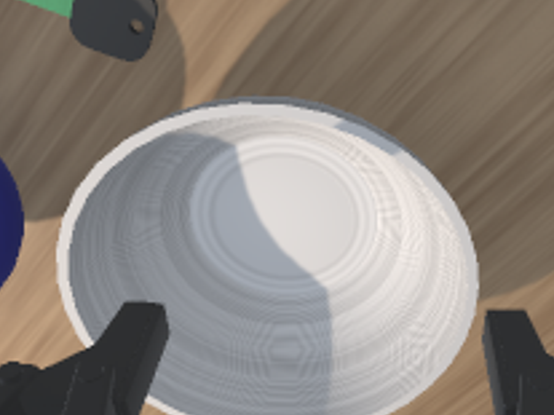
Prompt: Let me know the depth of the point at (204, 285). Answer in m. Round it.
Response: 0.24 m

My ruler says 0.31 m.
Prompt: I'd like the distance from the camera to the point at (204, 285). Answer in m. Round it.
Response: 0.31 m

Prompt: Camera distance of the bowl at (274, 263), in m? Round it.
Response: 0.31 m

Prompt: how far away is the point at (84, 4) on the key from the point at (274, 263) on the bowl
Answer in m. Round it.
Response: 0.13 m

